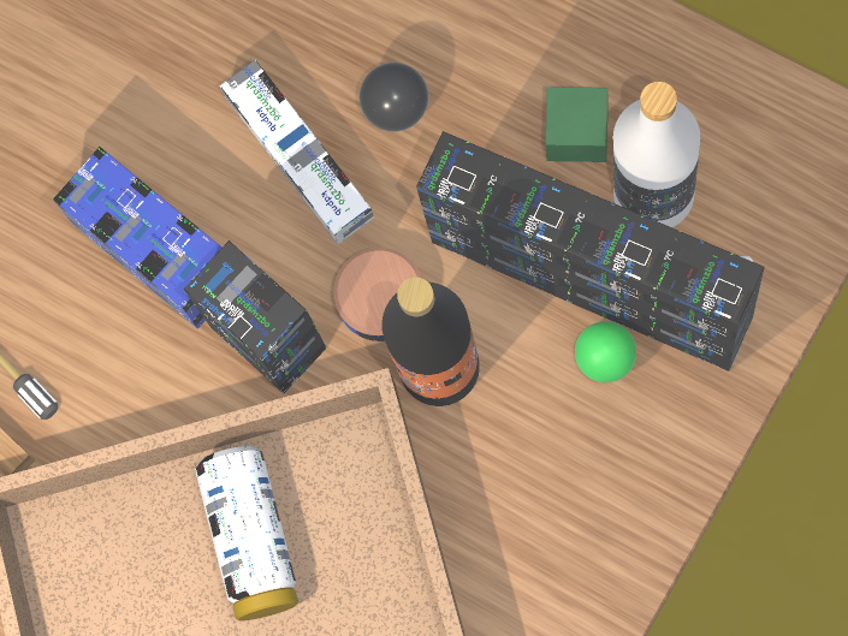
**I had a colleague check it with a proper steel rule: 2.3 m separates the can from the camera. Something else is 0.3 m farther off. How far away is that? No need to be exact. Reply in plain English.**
That would be 2.6 m.

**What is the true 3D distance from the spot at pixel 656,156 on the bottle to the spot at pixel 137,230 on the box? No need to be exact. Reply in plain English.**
Straight line: 0.5 m.

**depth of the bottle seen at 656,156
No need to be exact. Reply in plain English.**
Depth: 2.1 m.

